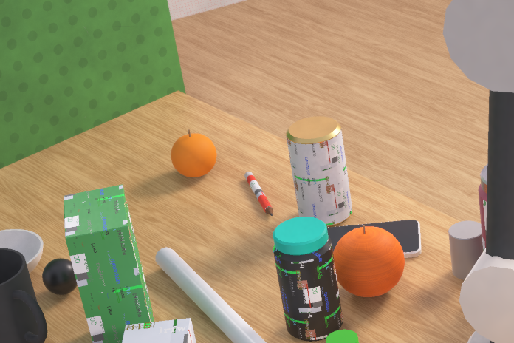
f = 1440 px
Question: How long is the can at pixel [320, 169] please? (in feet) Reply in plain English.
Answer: It's about 0.4 ft long.

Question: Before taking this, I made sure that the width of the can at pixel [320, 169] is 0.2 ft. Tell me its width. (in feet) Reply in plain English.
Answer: 0.2 ft, as you mentioned.

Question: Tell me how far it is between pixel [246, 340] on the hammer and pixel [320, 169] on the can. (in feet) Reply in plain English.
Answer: Straight line: 0.8 ft.

